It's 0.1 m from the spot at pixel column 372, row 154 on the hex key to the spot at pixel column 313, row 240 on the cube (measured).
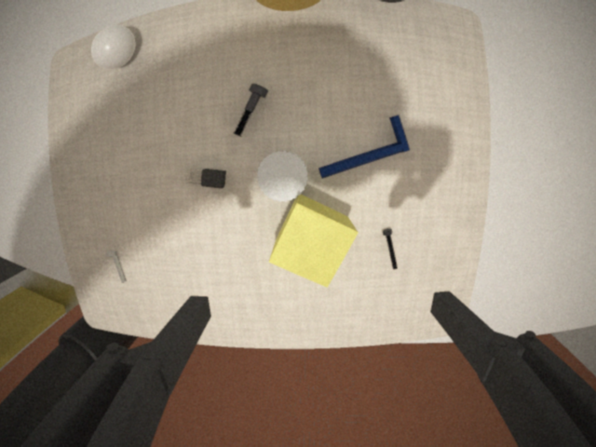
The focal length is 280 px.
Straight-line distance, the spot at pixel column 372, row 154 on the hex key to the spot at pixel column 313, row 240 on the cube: 0.1 m.
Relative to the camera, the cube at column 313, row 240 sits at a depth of 0.225 m.
